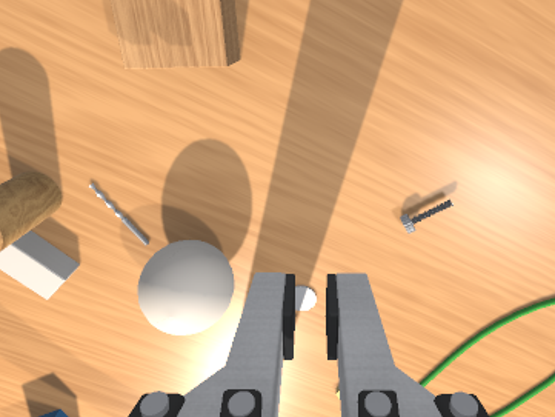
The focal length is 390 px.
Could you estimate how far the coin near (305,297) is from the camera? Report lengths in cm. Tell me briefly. Maybe 33 cm.
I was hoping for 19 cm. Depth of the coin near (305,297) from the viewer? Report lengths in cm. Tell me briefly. 33 cm.
